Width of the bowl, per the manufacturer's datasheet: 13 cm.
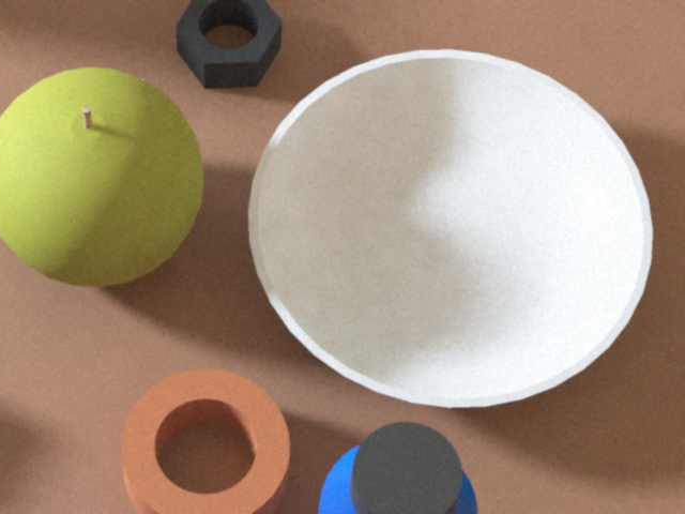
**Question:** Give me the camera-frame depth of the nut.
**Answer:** 71.3 cm

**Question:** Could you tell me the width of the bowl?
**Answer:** 13 cm

